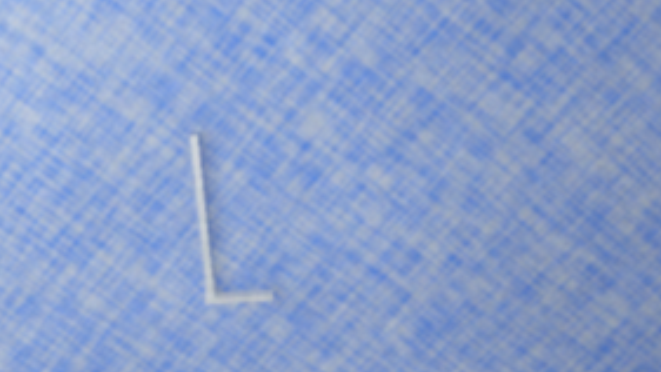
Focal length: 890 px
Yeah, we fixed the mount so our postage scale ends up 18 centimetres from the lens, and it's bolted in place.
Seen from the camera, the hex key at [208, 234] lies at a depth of 26 centimetres.
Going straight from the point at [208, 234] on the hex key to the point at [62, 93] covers 6 centimetres.
